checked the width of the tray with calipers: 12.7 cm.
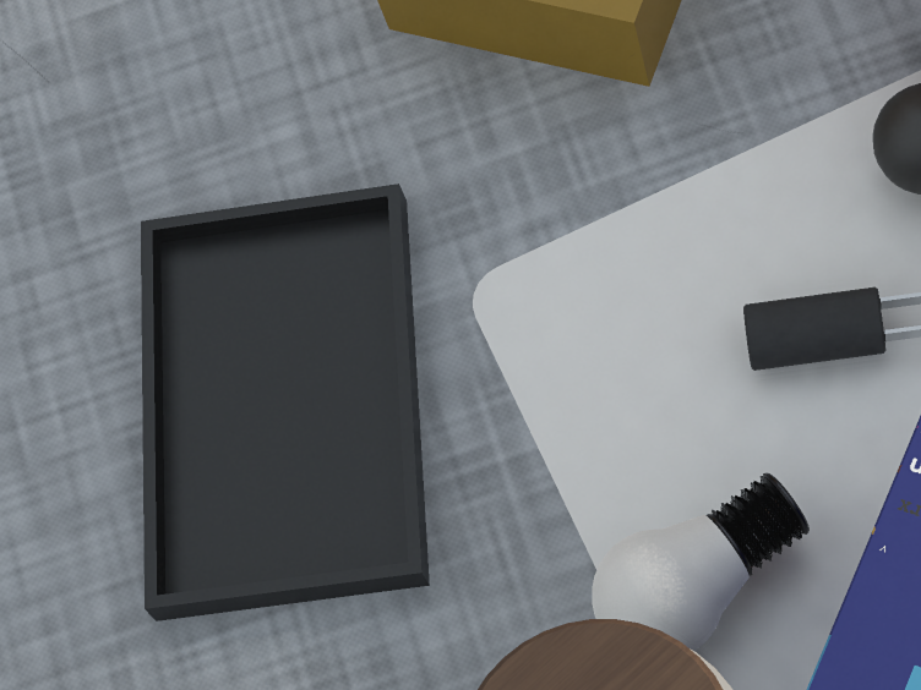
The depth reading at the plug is 108.7 cm.
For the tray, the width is 12.7 cm.
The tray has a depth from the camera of 113.4 cm.
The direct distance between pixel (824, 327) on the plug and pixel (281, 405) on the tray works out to 25.1 cm.
